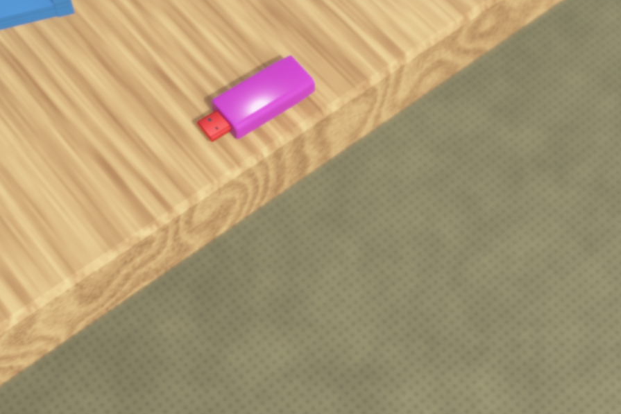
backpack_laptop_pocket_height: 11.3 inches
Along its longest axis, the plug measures 1.4 inches.
